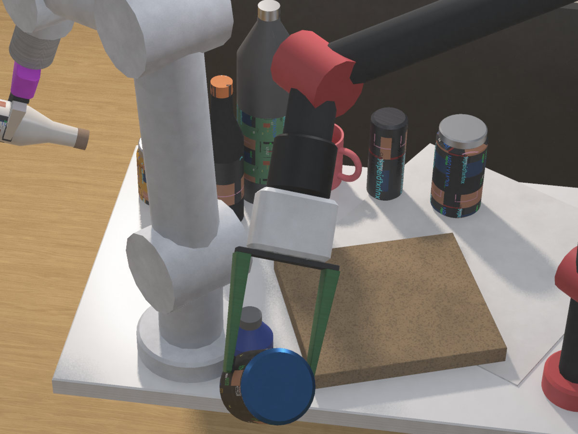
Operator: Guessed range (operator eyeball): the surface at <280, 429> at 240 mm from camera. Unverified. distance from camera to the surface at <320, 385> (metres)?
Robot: 1.99 meters
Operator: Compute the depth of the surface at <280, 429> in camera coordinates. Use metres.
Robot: 2.8 meters
